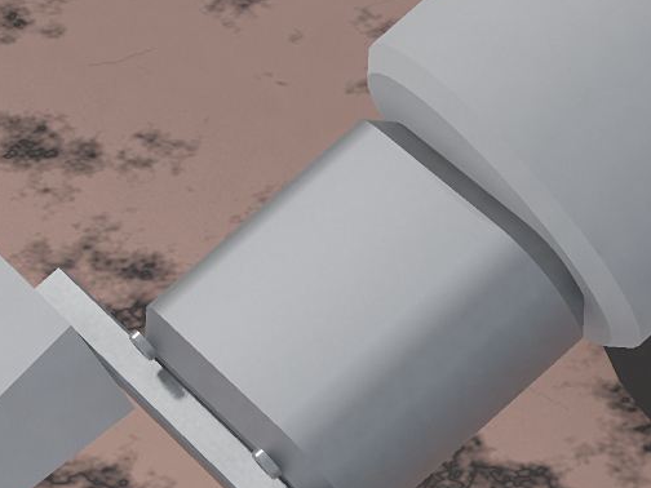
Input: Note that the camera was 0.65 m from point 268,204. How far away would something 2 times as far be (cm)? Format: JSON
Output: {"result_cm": 130}
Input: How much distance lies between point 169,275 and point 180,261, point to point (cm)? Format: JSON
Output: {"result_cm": 0.6}
